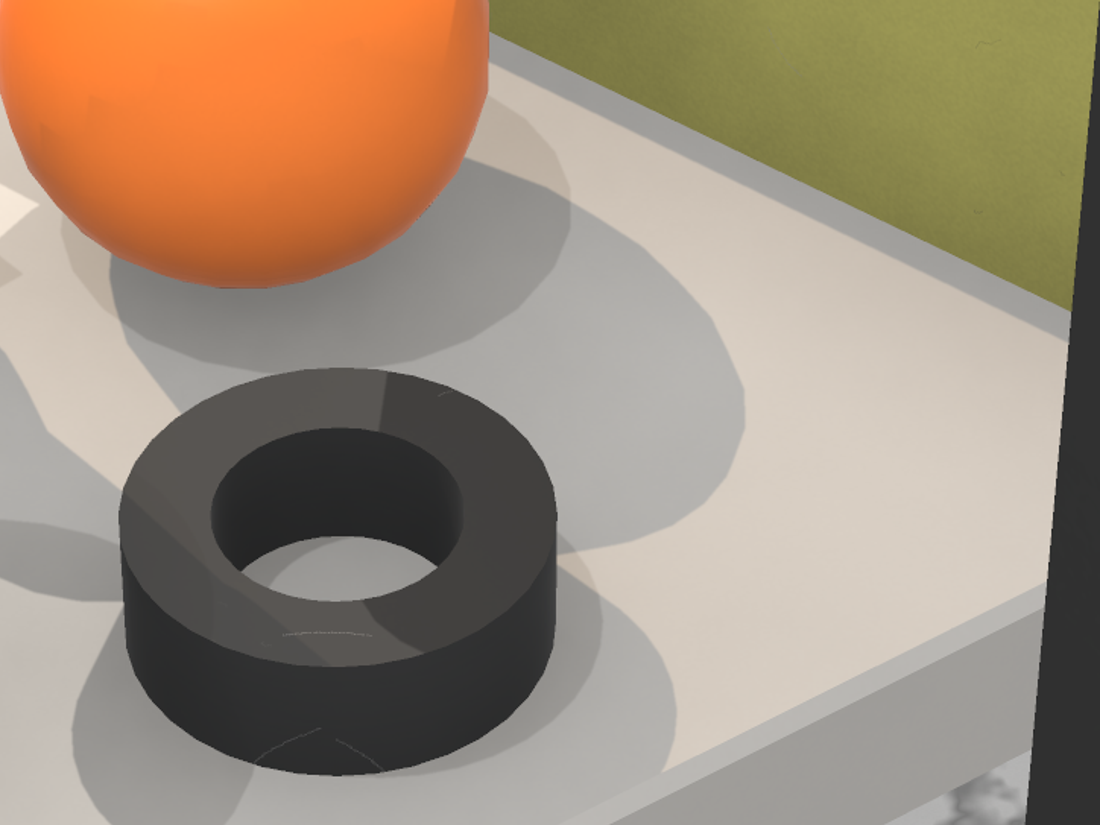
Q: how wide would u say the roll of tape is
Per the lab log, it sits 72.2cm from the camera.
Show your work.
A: Depth = 72.2 cm (given)
Edge pixels: (122, 572), (555, 572)
Span in pixels = 555 - 122 = 433 px
Focal length ≈ 5800 px
True span = depth · span in pixels / focal length = 72.2 · 433 / 5800 = 5.4 cm
